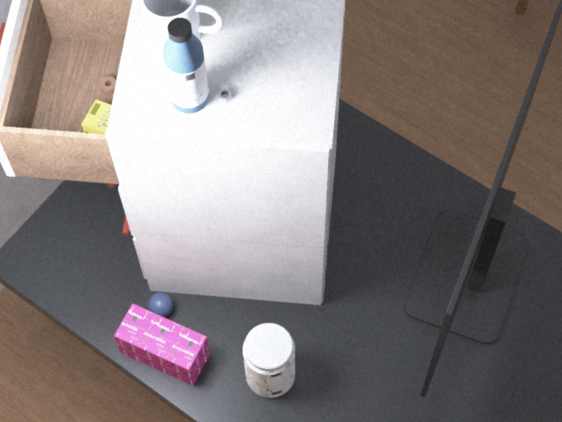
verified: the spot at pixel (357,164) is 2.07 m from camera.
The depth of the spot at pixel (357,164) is 2.07 m.
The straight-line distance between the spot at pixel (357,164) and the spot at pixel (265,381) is 0.48 m.
